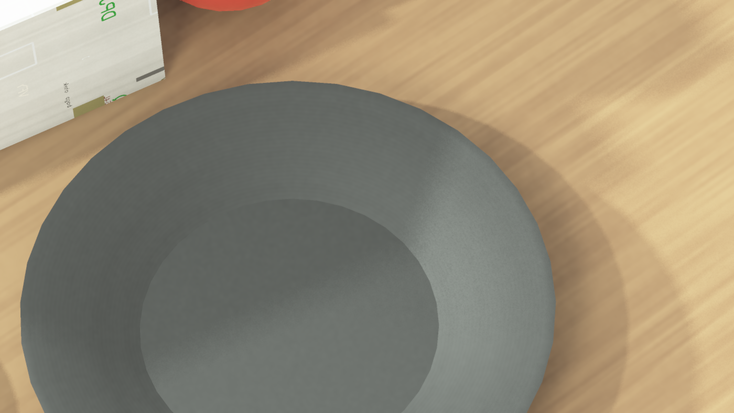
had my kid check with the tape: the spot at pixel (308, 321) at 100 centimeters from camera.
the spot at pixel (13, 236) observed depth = 102 centimeters
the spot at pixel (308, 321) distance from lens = 100 centimeters
